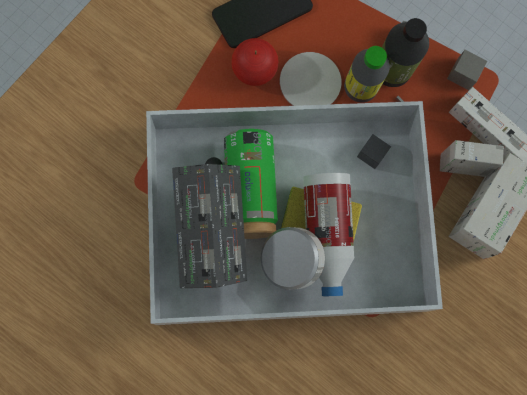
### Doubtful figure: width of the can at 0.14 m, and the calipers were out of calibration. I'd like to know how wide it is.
around 0.088 m

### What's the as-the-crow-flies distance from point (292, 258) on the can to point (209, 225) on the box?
around 0.125 m

